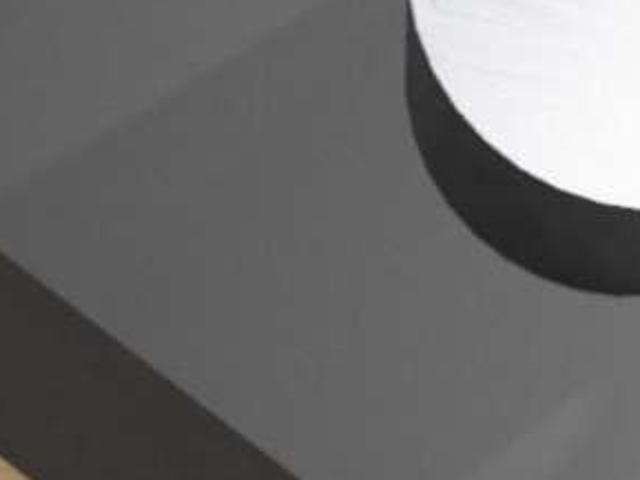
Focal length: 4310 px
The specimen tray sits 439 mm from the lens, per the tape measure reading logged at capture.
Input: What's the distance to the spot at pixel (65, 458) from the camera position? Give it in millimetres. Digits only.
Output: 1096
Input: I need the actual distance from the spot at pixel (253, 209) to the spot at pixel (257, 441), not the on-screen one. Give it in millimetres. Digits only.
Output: 43
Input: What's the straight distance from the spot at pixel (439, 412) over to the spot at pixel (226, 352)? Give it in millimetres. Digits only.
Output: 40
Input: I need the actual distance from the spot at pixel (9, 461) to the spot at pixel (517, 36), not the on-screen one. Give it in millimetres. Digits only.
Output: 462
